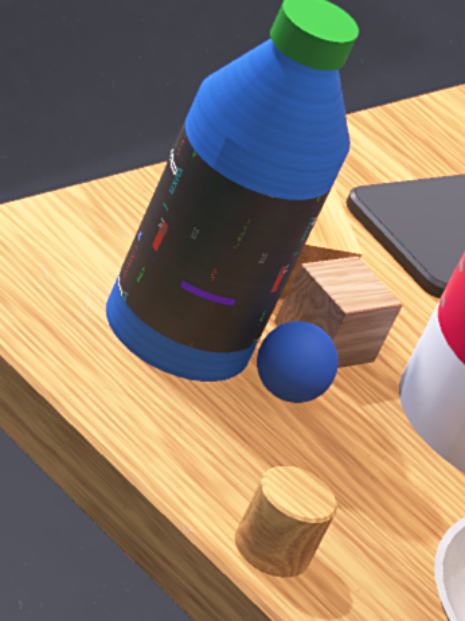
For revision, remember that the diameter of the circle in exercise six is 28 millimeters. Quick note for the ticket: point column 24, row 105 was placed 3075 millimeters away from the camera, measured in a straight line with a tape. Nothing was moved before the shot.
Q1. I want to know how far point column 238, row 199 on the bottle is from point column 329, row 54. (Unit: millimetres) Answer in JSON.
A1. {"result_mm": 65}

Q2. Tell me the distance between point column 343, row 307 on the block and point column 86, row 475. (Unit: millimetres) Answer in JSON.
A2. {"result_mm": 134}

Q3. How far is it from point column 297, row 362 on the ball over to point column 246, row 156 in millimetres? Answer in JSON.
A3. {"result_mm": 93}

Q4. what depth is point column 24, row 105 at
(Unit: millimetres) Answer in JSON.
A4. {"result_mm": 3075}

